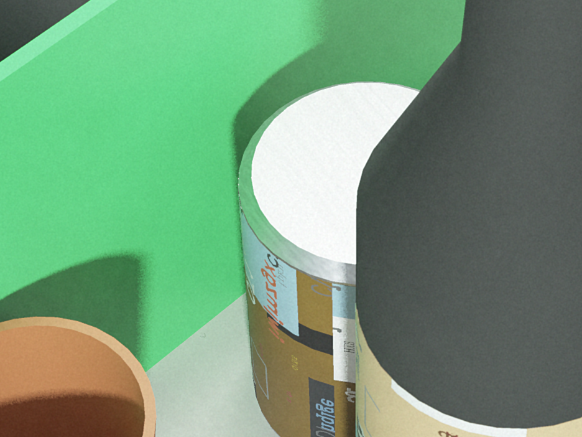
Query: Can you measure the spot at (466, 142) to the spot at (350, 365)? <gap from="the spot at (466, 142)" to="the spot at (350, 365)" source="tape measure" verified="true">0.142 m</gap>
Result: 0.142 m
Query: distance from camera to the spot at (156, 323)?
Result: 0.536 m
